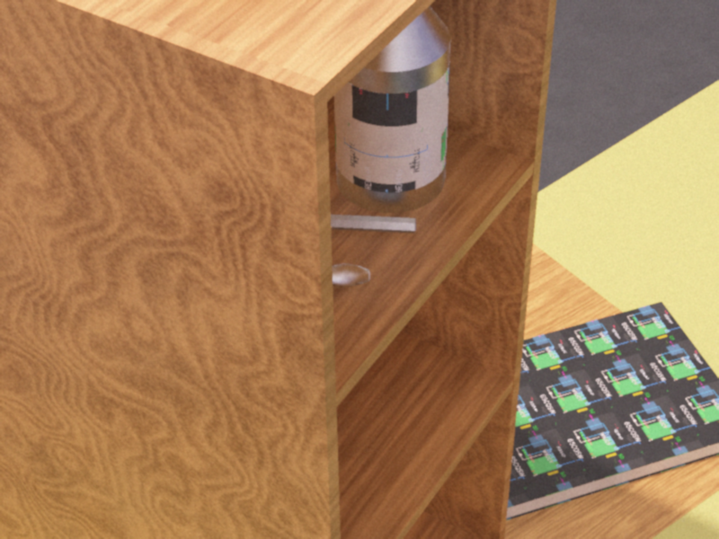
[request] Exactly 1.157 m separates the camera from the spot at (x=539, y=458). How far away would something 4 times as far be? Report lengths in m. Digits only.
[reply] 4.628
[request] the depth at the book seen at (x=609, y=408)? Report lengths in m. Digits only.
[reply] 1.195
